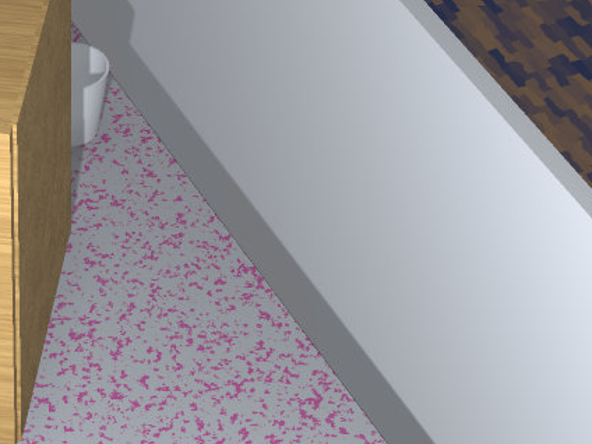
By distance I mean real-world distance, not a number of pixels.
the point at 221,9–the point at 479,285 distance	0.52 m
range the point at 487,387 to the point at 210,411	0.26 m
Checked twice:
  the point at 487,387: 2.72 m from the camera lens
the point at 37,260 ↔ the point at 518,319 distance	0.41 m
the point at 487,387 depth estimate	2.72 m
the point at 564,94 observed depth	4.13 m
